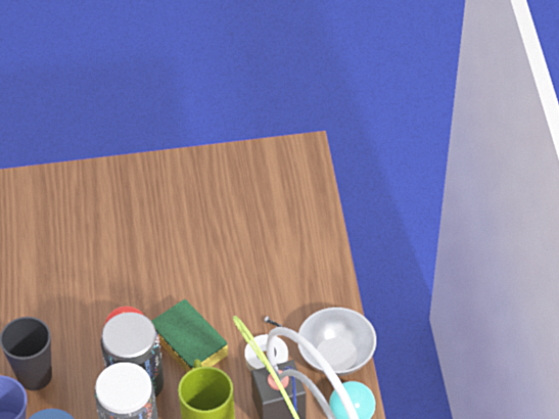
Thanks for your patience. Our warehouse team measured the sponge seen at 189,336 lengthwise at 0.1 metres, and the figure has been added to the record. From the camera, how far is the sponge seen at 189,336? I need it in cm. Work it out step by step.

True span = 10.0 cm (given)
Edge pixels: (164, 312), (213, 364)
Span in pixels = sqrt((213 - 164)^2 + (364 - 312)^2) = 71 px
Focal length: about 1680 px
Distance from the camera = focal length * true span / span in pixels = 1680 * 10.0 / 71 = 236.6 cm
